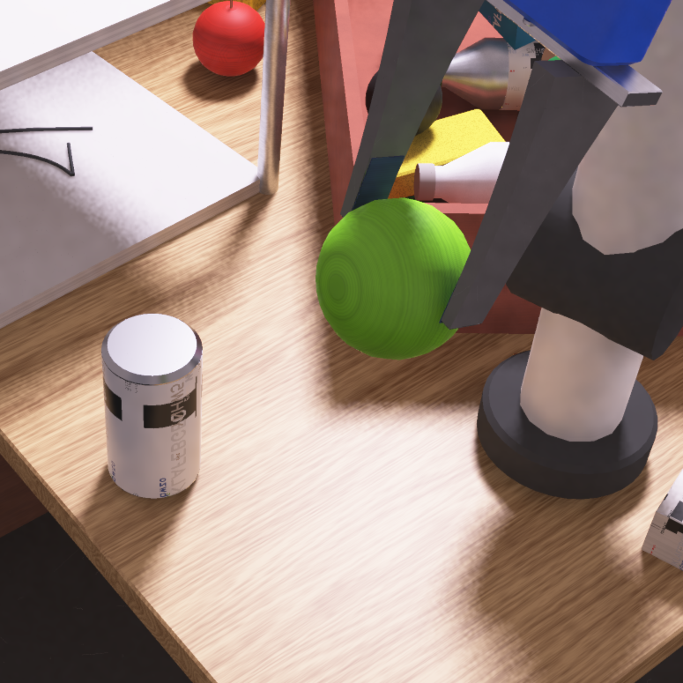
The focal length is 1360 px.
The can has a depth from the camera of 88cm.
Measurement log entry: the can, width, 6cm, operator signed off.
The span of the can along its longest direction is 12cm.
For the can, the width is 6cm.
